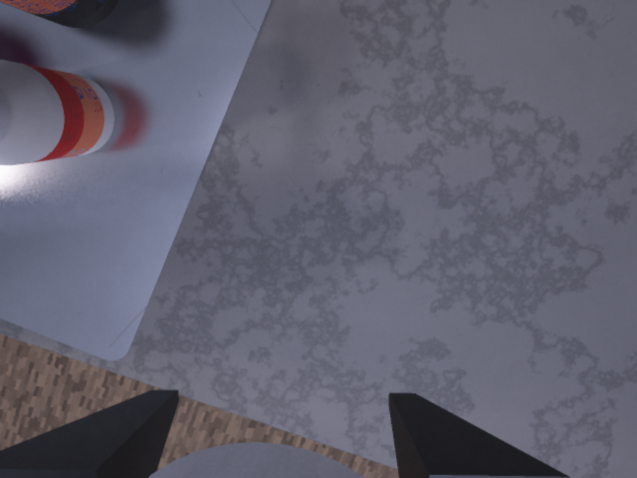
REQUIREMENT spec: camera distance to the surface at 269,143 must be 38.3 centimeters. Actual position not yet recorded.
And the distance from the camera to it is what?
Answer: Close to 30.2 centimeters.
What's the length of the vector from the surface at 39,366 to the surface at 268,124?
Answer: Just about 101.4 centimeters.
